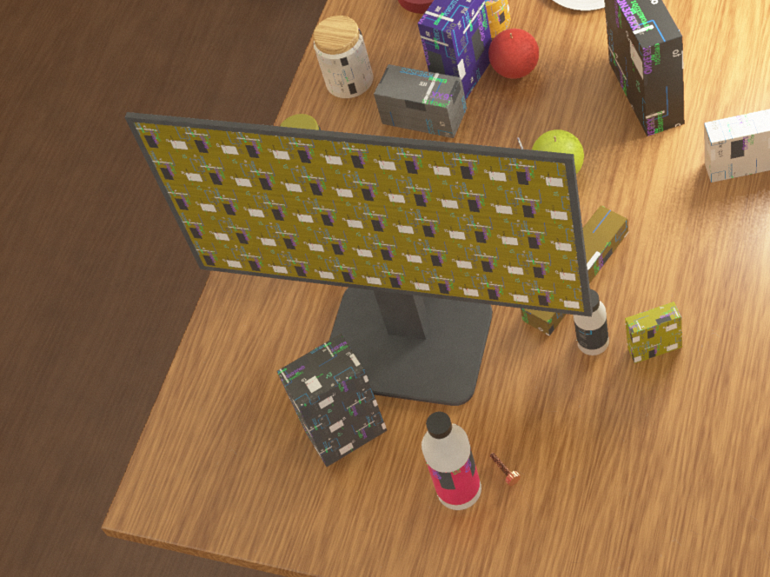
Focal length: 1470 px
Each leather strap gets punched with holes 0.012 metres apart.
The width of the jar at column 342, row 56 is 0.08 metres.
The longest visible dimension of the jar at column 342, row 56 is 0.13 metres.
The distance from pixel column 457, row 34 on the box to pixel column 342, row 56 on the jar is 0.19 metres.
